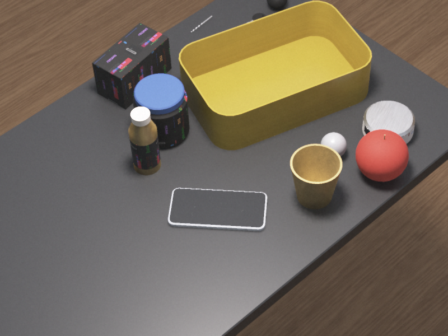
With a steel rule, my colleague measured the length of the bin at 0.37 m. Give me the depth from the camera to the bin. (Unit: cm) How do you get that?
Physical size ~ 37.0 cm (from the question)
Opposite edges: (188, 105), (365, 43)
Apparent size = sqrt((365 - 188)**2 + (105 - 43)**2) = 188 px
Focal length ~ 1010 px
Depth = focal length * physical size / apparent size = 1010 * 37.0 / 188 = 198.8 cm
